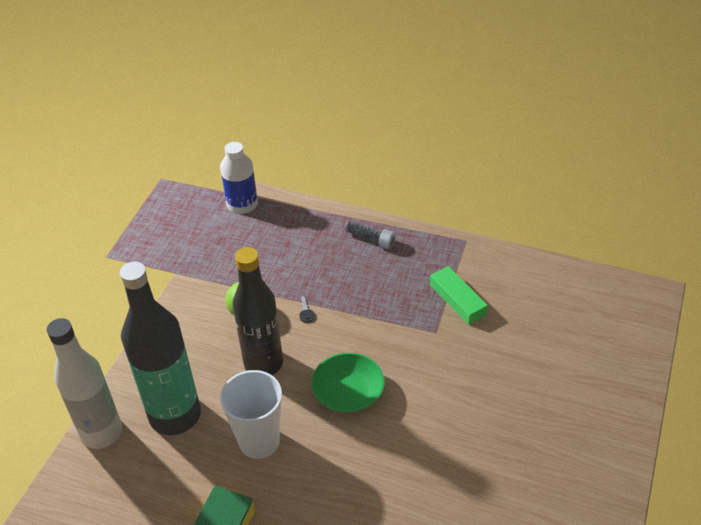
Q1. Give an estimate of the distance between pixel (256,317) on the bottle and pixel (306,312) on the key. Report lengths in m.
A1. 0.2 m

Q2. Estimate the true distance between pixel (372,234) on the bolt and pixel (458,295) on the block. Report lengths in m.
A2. 0.2 m

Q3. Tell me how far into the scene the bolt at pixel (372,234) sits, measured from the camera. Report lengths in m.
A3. 1.5 m

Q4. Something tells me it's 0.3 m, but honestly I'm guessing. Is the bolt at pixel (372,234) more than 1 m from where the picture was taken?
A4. yes

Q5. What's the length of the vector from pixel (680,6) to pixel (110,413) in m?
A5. 3.3 m

